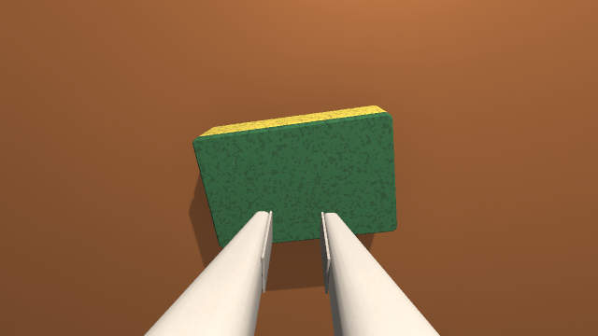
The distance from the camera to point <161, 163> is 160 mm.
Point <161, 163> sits 160 mm from the camera.
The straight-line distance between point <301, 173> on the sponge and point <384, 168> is 35 mm.
